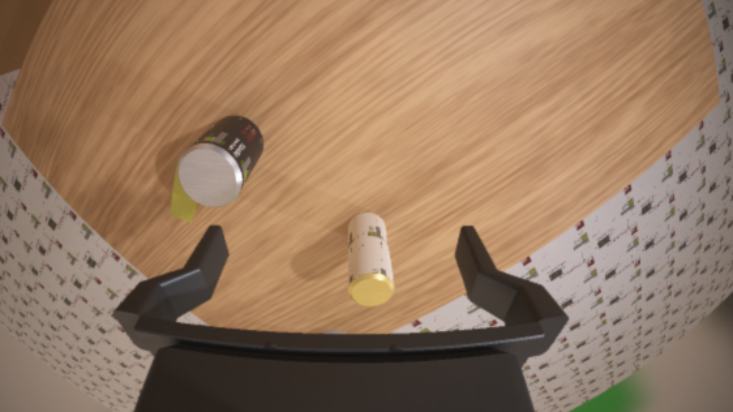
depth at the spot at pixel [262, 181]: 17.4 inches
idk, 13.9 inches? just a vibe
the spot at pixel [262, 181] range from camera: 17.4 inches
